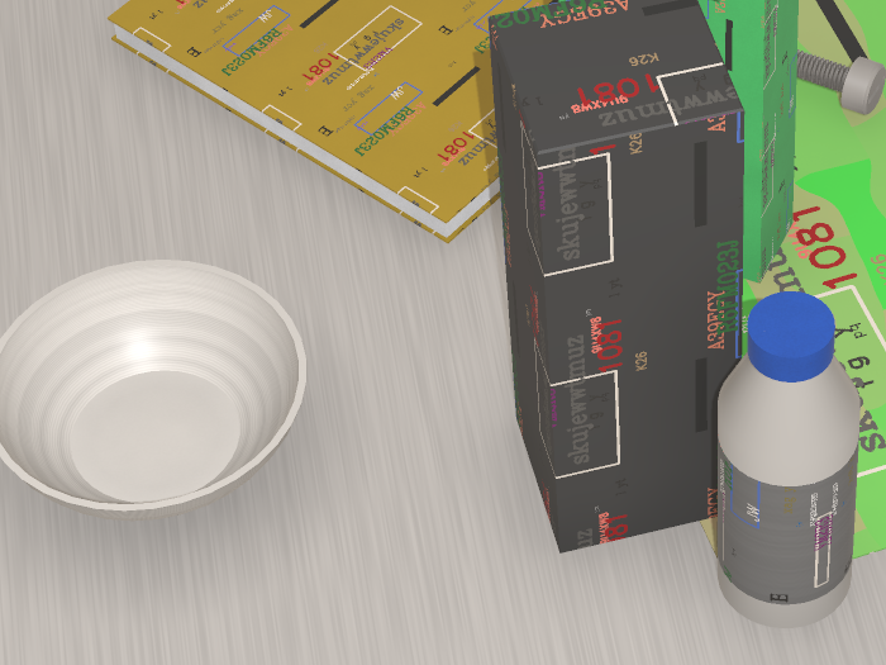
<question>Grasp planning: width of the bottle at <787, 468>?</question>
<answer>~4.9 cm</answer>
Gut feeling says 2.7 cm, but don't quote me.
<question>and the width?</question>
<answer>~4.9 cm</answer>
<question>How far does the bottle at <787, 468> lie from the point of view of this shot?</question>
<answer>~111.7 cm</answer>
